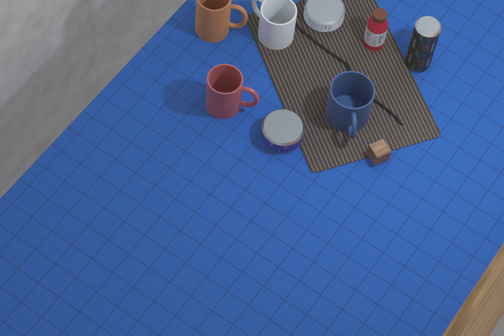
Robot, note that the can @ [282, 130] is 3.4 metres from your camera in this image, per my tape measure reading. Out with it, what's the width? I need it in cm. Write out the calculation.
Depth = 340.0 cm (as stated)
Edge pixels: (260, 130), (304, 130)
Size in pixels = 304 - 260 = 44 px
Focal length ~ 1310 px
True size = depth * size in pixels / focal length = 340.0 * 44 / 1310 = 11.4 cm
